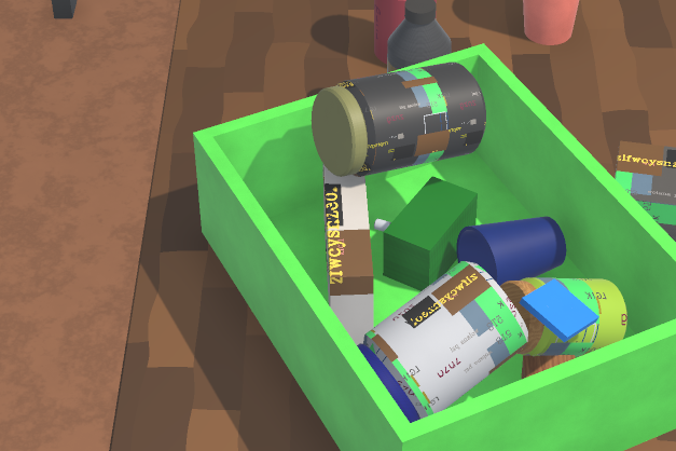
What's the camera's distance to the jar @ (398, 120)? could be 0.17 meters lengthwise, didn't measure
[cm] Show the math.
True size: about 15.4 cm
Edge pixels: (313, 136), (484, 102)
Apparent size = sqrt((484 - 313)^2 + (136 - 102)^2) = 174 px
Focal length: about 1610 px
Depth = focal length * true size / apparent size = 1610 * 15.4 / 174 = 142.5 cm
